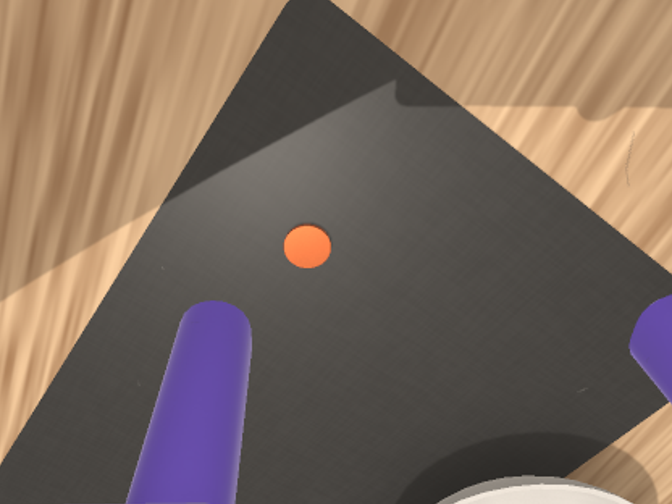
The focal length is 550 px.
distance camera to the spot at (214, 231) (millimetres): 206
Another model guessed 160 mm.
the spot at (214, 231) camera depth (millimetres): 206
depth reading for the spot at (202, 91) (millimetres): 183
